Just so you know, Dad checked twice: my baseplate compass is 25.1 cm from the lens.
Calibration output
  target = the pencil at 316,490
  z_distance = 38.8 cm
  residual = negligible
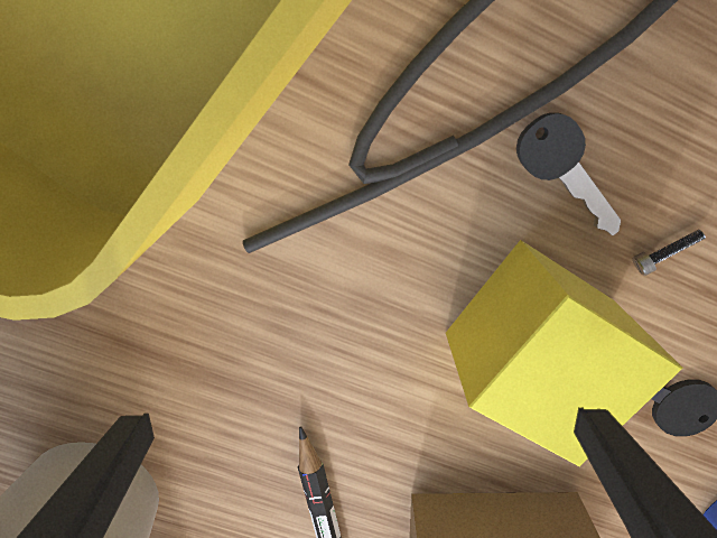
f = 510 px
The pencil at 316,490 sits 38.8 cm from the camera.
